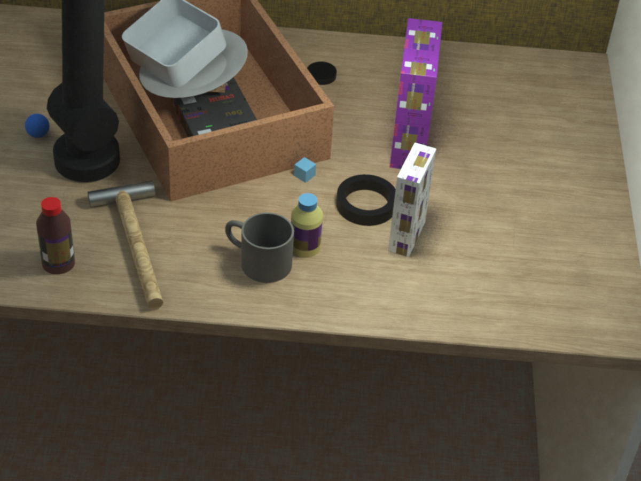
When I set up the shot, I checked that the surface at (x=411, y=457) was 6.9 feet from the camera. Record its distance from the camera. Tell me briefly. That's given as 6.9 feet.
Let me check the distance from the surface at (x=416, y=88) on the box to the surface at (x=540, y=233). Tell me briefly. I get 0.8 feet.
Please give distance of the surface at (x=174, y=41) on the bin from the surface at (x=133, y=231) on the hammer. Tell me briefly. Straight line: 1 foot.
